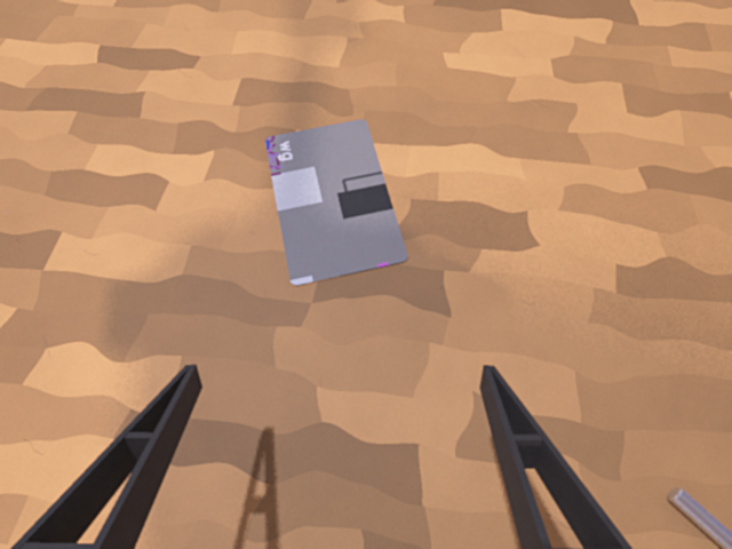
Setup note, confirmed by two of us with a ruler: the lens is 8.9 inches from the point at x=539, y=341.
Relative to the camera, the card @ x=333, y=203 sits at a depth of 10.3 inches.
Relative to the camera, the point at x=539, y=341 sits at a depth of 8.9 inches.
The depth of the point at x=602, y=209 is 10.2 inches.
